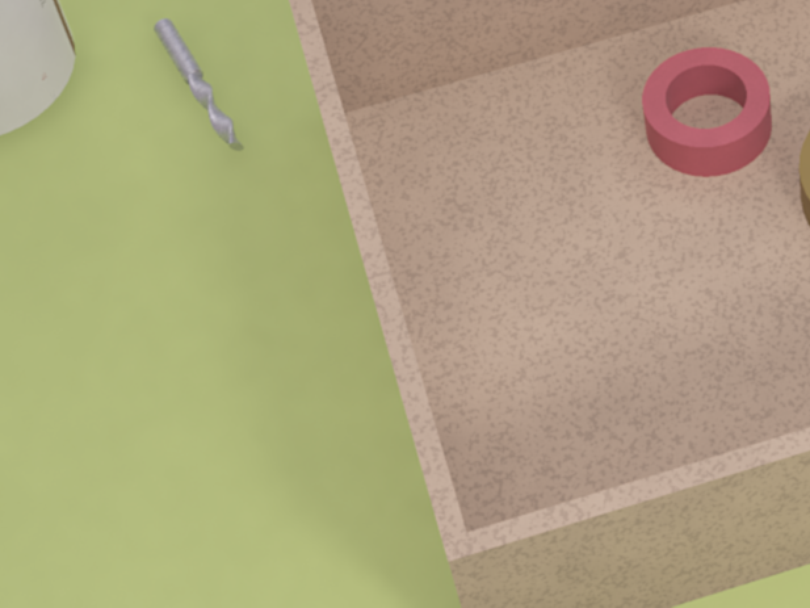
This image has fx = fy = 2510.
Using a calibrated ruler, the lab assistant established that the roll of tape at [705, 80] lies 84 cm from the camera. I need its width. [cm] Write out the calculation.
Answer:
Depth = 84.0 cm (from the question)
Edge pixels: (643, 112), (771, 112)
Apparent span = 771 − 643 = 128 px
Physical span = depth × apparent span / focal length = 84.0 × 128 / 2510 = 4.3 cm
